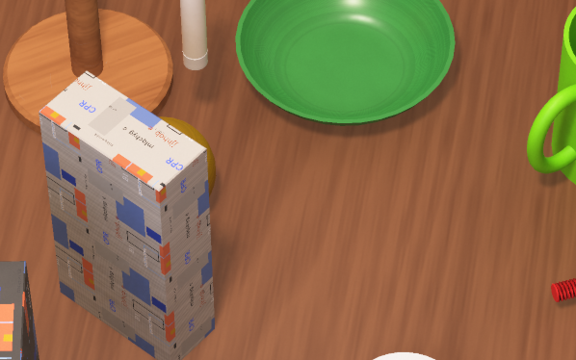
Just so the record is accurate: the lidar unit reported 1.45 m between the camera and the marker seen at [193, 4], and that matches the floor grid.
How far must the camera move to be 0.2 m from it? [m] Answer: 1.25 m
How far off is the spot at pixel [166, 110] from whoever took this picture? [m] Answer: around 1.56 m
